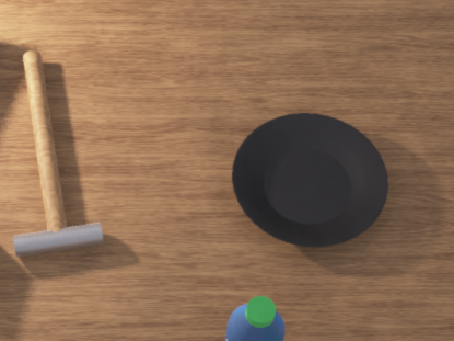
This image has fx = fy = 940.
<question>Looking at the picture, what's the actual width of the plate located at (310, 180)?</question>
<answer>Measured across, the plate located at (310, 180) comes to 20 centimetres.</answer>
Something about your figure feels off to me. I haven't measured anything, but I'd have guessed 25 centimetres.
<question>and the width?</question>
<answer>The width across the plate located at (310, 180) works out to 20 centimetres.</answer>
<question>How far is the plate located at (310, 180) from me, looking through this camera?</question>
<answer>The depth of the plate located at (310, 180) is 123 centimetres.</answer>
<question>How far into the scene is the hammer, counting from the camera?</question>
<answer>The range from the camera to the hammer is 121 centimetres.</answer>
